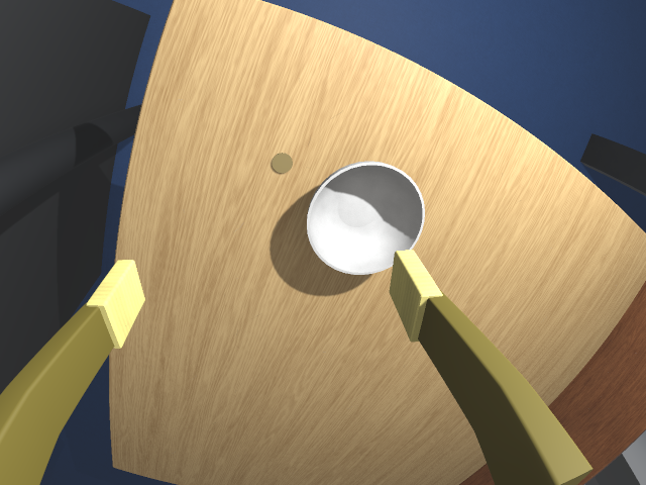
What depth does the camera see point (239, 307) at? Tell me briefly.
That's 47.6 cm.
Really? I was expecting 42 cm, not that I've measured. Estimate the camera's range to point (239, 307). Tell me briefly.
47.6 cm from the camera.
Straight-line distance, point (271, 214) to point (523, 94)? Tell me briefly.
Estimated: 130.4 cm.
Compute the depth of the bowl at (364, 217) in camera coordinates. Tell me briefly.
Roughly 43.3 cm from the viewpoint.
